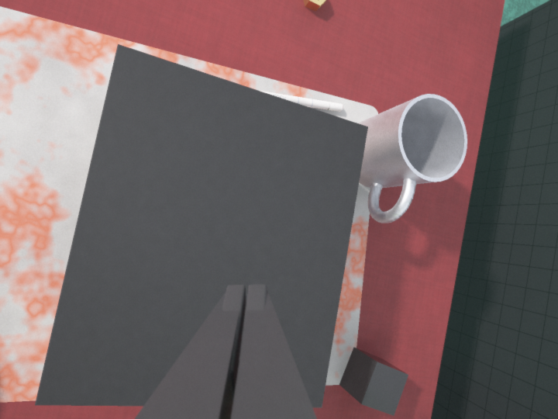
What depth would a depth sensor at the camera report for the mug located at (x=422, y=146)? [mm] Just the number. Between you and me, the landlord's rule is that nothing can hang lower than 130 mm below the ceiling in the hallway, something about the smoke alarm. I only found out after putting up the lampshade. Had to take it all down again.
334
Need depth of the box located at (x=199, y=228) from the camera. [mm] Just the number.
207
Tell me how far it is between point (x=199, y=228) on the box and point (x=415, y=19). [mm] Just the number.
329
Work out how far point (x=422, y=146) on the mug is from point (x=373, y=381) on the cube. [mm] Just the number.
216
